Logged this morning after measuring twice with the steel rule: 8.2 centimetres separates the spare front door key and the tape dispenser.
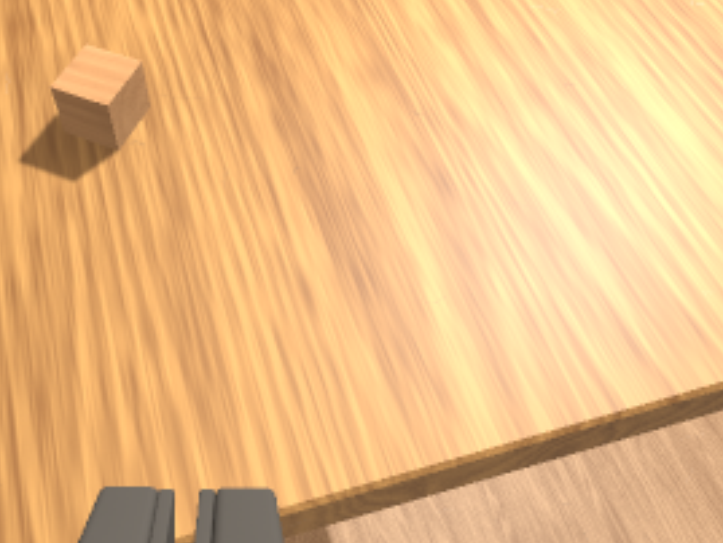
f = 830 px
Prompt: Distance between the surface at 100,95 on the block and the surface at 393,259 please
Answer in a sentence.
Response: I get 14.4 centimetres.

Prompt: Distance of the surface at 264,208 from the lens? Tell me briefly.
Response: Estimated at 35.5 centimetres.

